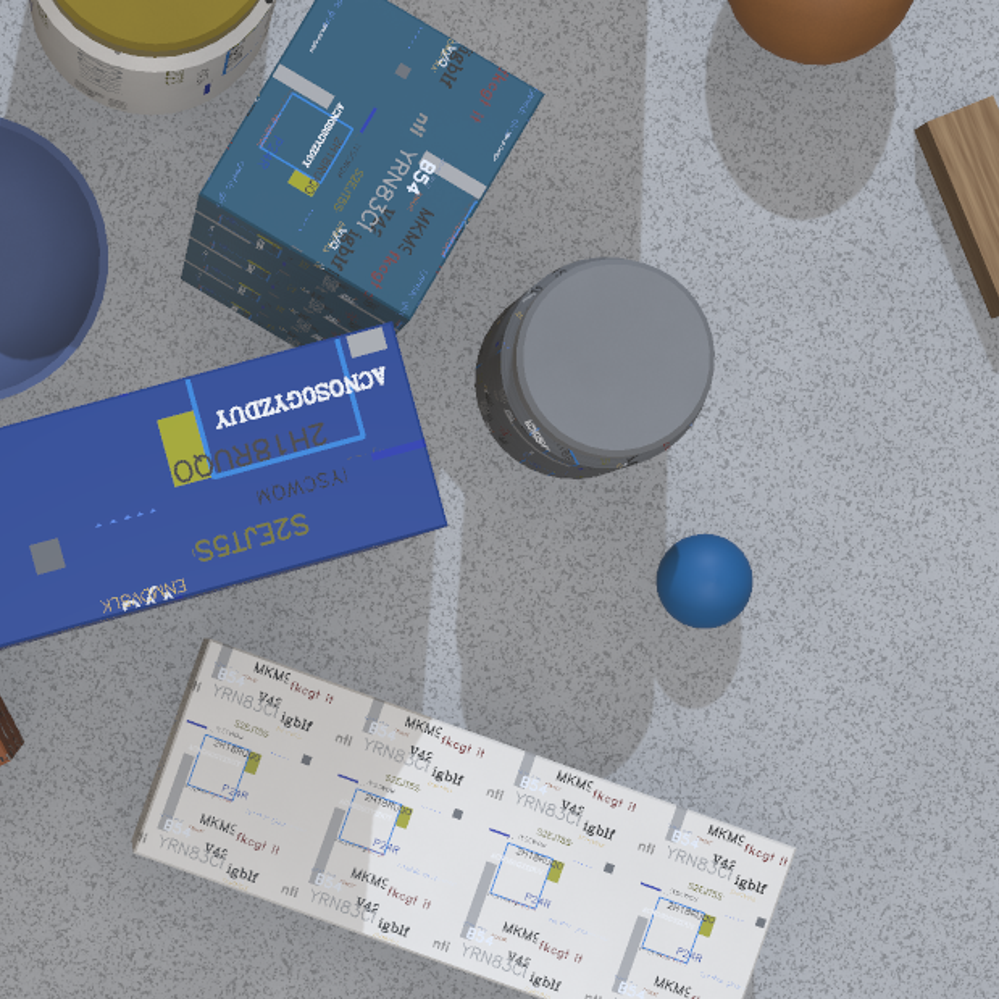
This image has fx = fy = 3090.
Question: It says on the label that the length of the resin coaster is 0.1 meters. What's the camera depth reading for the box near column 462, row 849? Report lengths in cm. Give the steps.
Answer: Actual span ≈ 21.0 cm
Edges: (167, 744), (758, 955)
Apparent span = sqrt((758 - 167)^2 + (955 - 744)^2) = 628 px
Distance from the camera = focal length * actual span / apparent span = 3090 * 21.0 / 628 = 103.3 cm
